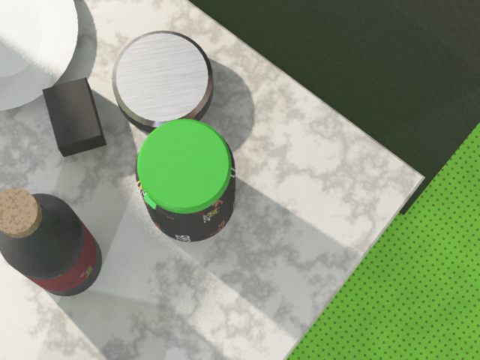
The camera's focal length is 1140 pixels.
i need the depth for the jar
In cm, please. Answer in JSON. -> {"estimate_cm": 83.2}
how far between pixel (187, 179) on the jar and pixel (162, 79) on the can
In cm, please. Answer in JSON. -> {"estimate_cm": 14.9}
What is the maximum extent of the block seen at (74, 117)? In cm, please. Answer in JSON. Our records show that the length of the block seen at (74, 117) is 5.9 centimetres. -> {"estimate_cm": 5.9}
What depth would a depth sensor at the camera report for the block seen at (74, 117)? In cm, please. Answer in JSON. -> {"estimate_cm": 94.4}
